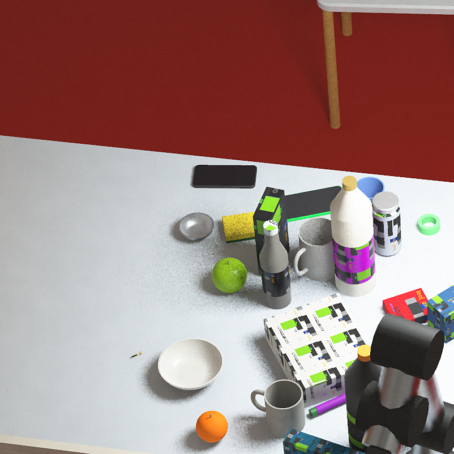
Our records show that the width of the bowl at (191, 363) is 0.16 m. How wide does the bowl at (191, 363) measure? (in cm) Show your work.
Real size = 16.0 cm (your figure)
No estimate is needed, so the answer is 16.0 cm.
